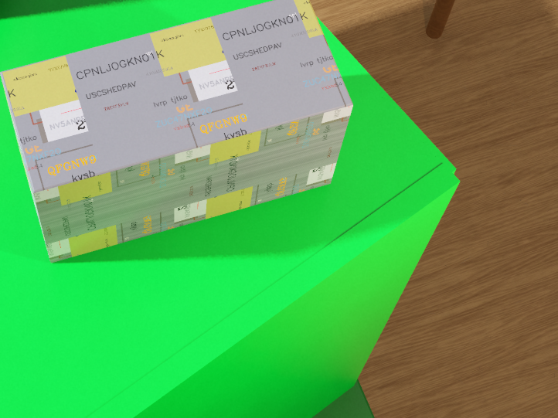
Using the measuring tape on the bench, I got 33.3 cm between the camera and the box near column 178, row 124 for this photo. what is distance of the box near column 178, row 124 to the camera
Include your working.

Distance from the camera ~ 33.3 cm (as stated)
So the depth is 33.3 cm.
